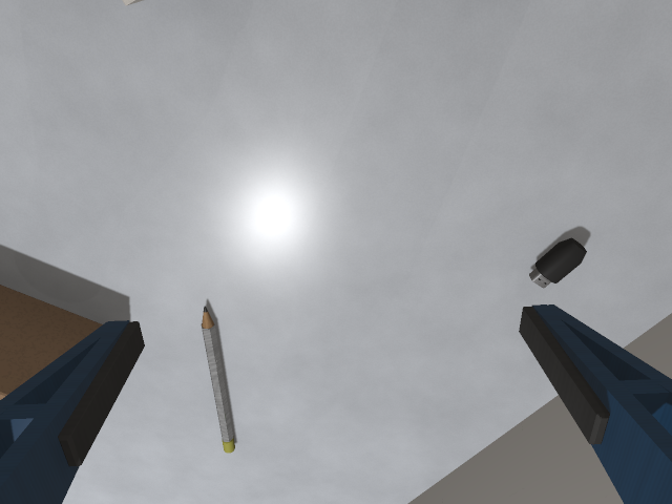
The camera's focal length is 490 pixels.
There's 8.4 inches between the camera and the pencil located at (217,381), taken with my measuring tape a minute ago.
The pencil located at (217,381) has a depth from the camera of 8.4 inches.
